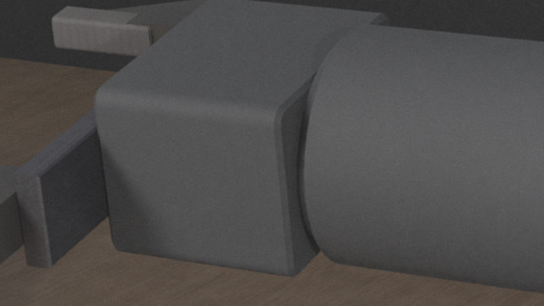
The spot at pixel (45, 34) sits 5.147 meters from the camera.
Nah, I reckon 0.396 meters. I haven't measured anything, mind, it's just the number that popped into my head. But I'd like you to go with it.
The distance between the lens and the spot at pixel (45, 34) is 5.147 meters.
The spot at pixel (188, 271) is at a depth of 3.751 meters.
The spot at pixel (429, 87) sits 0.499 meters from the camera.
